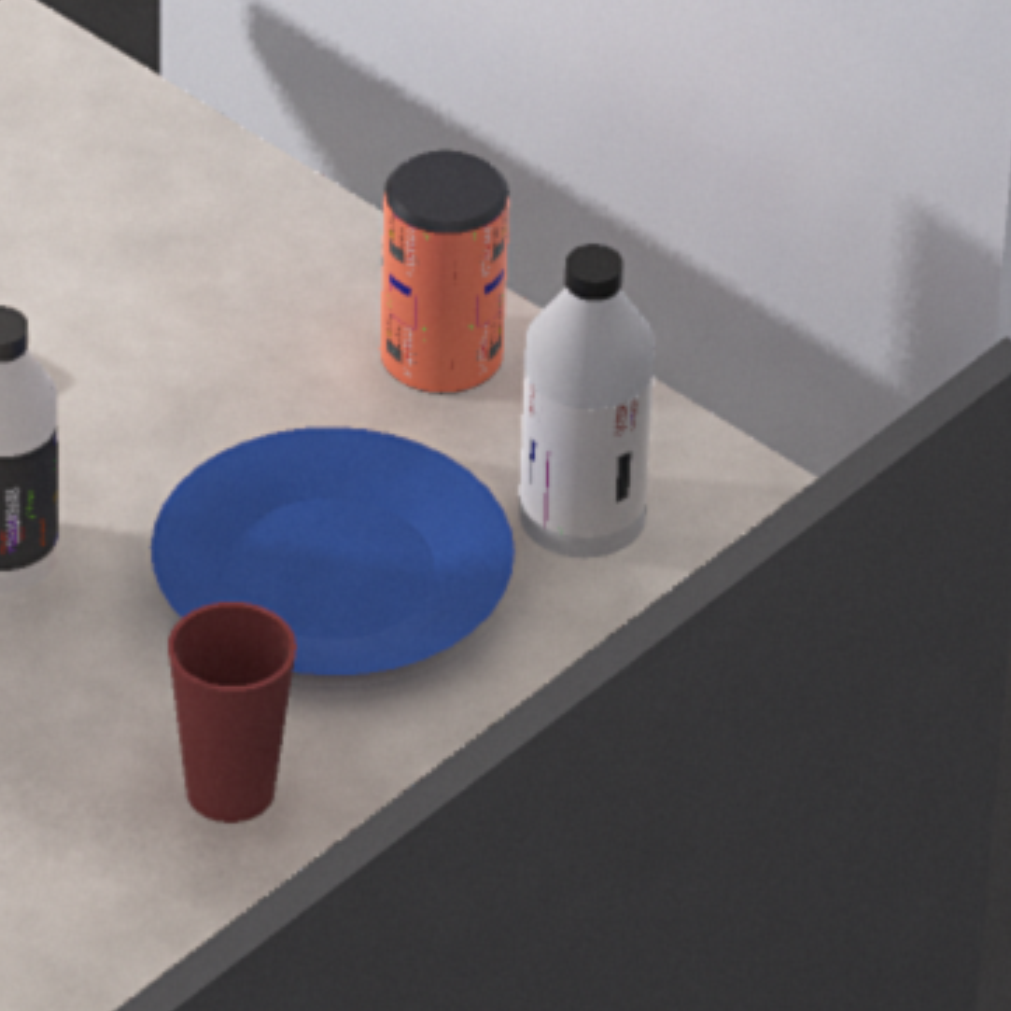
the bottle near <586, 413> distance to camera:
4.84 m.
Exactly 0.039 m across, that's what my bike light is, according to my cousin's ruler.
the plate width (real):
0.19 m.
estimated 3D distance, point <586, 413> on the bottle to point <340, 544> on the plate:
0.16 m.
